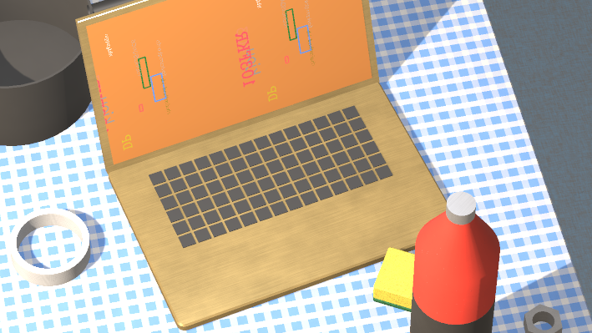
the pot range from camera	3.18 meters
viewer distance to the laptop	3.08 meters
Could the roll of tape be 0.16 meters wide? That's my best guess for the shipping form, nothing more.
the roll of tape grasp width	0.09 meters
